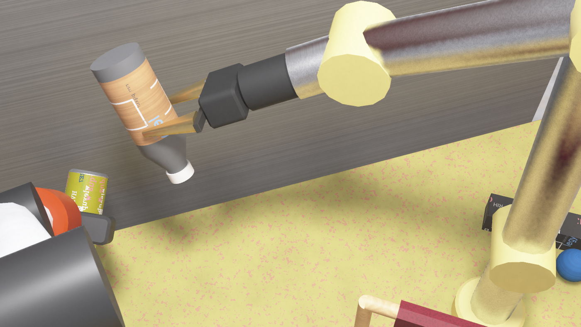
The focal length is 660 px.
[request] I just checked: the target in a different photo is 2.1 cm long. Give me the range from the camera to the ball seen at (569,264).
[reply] 92 cm
